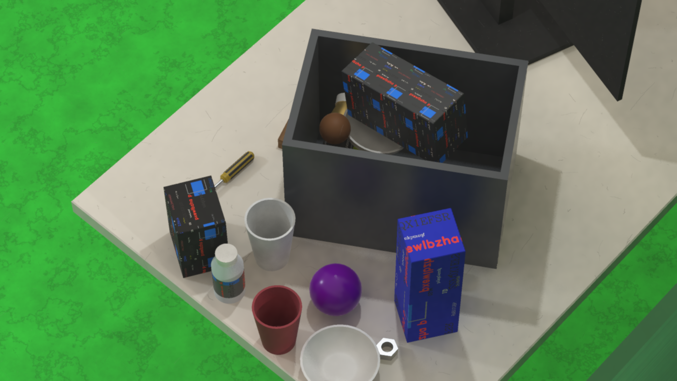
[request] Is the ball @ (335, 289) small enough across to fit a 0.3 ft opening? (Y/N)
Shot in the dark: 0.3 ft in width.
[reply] Y.
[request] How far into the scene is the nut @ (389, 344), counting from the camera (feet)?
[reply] 8.5 ft.
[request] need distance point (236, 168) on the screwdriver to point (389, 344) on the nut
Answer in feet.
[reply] 1.2 ft.
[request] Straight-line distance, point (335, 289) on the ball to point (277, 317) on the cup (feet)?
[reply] 0.3 ft.
